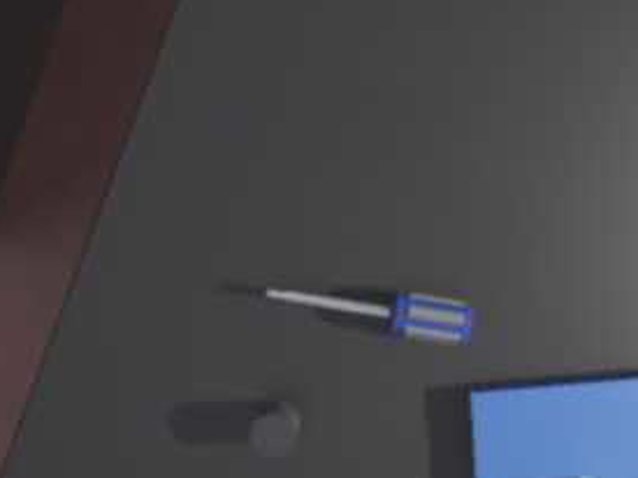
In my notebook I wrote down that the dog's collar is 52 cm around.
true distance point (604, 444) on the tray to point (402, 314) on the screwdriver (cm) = 14.7
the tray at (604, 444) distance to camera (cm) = 42.4
